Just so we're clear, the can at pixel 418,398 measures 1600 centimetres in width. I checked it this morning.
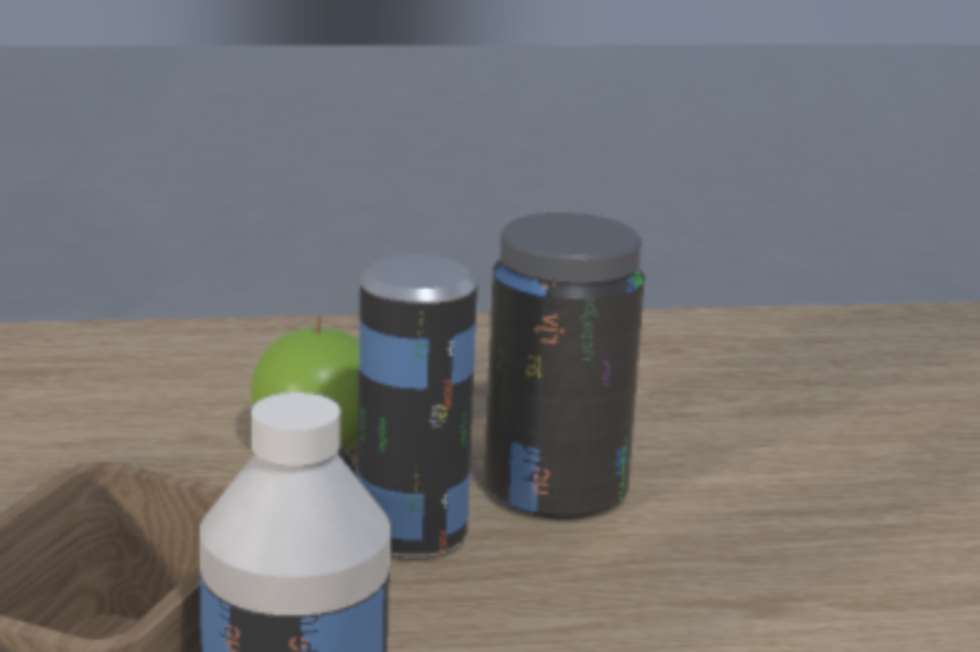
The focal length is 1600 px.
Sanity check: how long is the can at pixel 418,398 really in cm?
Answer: 14 centimetres
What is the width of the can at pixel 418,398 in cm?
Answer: 1600 centimetres can't be right. It looks like about 5.1 centimetres.
